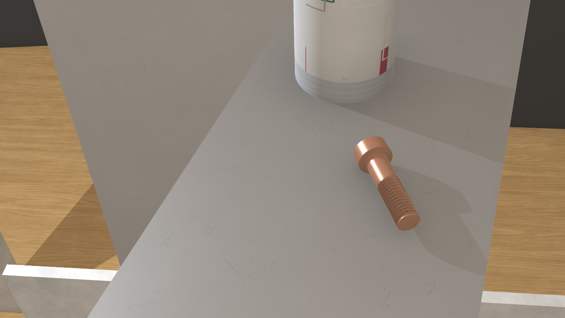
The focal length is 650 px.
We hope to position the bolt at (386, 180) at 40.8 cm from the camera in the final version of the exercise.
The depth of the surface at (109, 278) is 98.9 cm.
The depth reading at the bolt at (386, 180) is 32.1 cm.
